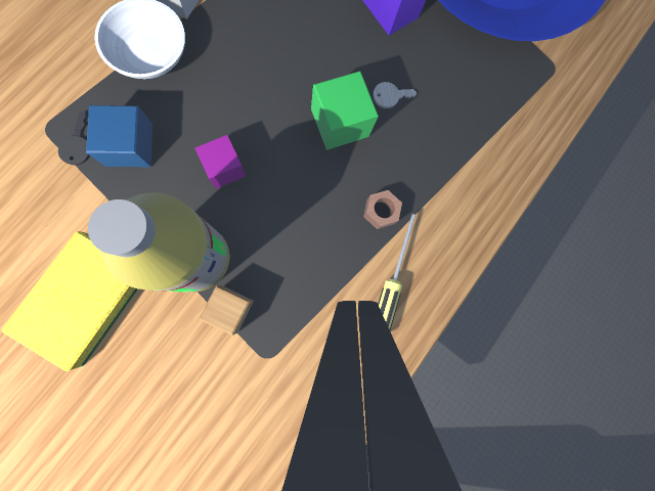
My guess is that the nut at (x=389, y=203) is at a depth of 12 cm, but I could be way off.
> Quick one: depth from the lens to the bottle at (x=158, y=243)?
The bottle at (x=158, y=243) has a depth from the camera of 22 cm.
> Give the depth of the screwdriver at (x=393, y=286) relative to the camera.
The screwdriver at (x=393, y=286) sits 35.1 cm from the camera.
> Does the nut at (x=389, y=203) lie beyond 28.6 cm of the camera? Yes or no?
Yes
